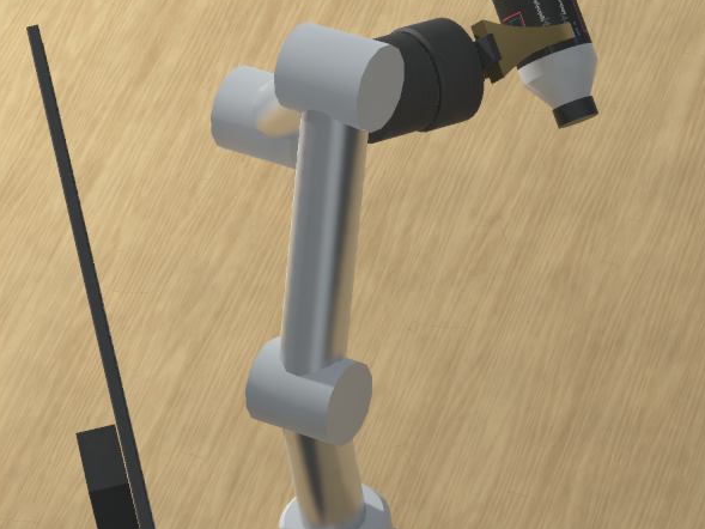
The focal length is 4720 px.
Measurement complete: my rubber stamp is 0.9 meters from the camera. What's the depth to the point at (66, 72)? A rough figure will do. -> The point at (66, 72) sits about 3.6 meters away.
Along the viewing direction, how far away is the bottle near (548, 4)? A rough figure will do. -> Maybe 3.3 meters.
